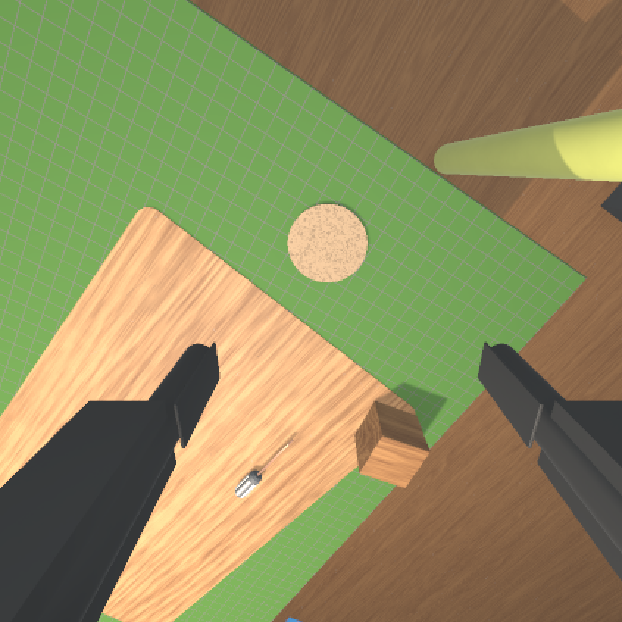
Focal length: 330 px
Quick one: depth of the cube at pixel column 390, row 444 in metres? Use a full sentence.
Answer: The distance between the lens and the cube at pixel column 390, row 444 is 0.389 m.
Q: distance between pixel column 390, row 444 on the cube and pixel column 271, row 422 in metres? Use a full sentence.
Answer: In the real scene, pixel column 390, row 444 on the cube and pixel column 271, row 422 are separated by 0.162 m, point to point.
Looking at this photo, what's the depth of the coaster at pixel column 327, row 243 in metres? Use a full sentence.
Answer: The scene depth at the coaster at pixel column 327, row 243 is 0.358 m.
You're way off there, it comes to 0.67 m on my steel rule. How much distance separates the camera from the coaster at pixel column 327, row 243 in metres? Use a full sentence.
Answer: The camera sees the coaster at pixel column 327, row 243 at a depth of 0.67 m.
